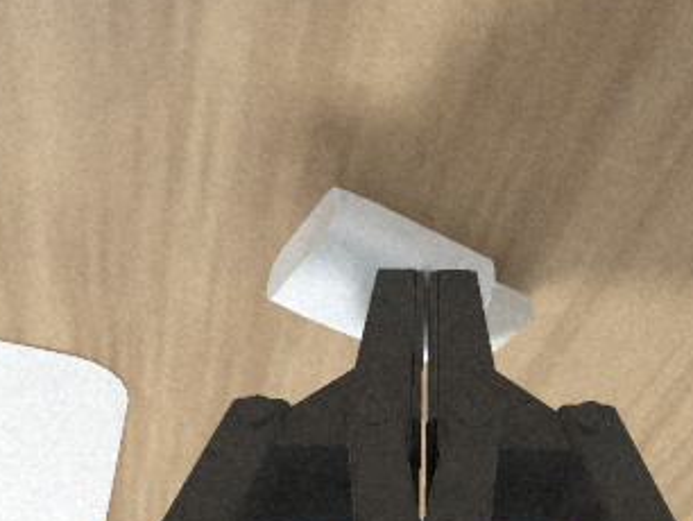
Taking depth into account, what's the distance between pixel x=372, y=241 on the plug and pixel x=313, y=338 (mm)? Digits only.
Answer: 41
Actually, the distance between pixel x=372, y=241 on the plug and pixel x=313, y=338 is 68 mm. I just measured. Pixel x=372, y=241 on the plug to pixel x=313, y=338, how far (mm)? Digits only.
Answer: 68
